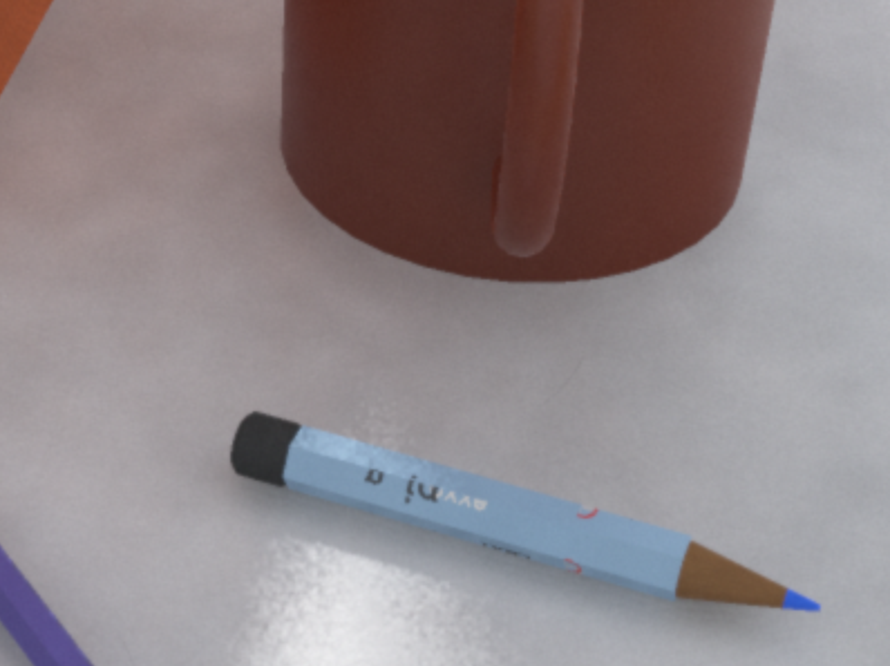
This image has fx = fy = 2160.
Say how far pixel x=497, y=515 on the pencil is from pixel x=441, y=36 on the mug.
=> 8.4 centimeters
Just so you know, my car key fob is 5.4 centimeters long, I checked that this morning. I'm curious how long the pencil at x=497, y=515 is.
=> 9.2 centimeters
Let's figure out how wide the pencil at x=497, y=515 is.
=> 1 centimeter
